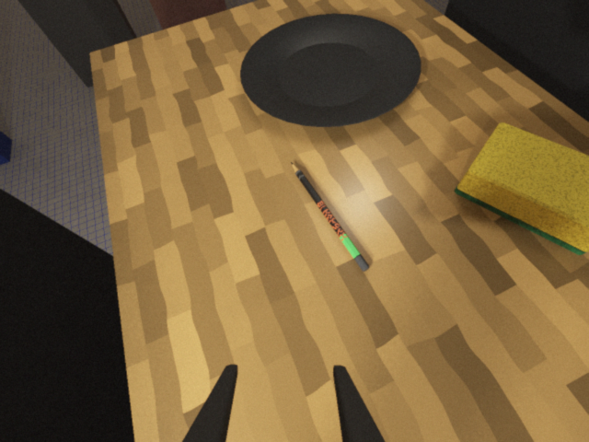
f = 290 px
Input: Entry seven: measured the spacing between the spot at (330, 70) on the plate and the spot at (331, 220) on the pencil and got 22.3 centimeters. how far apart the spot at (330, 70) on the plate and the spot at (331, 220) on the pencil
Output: 22.3 centimeters
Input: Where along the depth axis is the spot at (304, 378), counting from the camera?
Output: 21.9 centimeters
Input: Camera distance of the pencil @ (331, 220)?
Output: 27.3 centimeters
